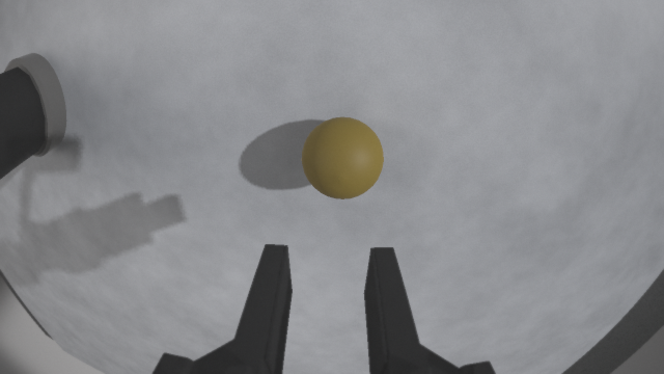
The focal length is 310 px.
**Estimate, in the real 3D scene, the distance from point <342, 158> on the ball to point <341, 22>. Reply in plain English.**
I get 7.2 centimetres.

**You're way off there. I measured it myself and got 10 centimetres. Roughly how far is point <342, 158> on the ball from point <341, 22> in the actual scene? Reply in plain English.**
I'll go with the given 10 centimetres.

